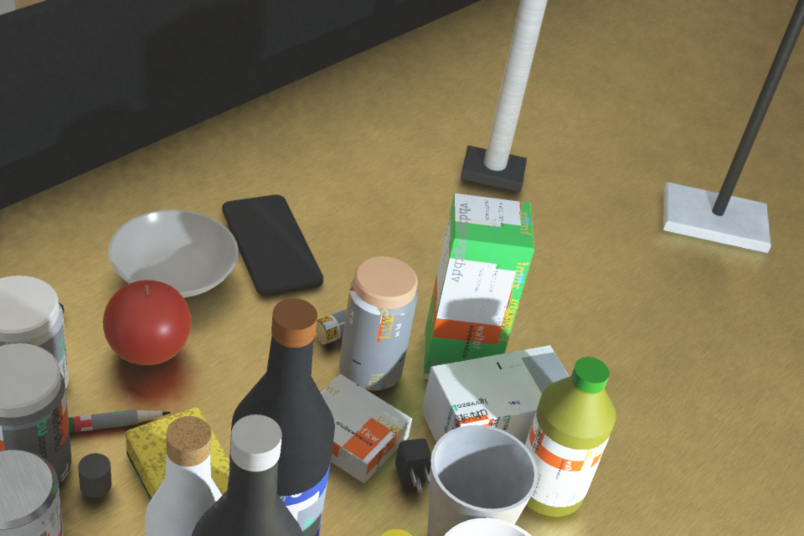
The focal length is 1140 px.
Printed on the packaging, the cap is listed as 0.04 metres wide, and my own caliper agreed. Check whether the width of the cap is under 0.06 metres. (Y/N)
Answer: Y.
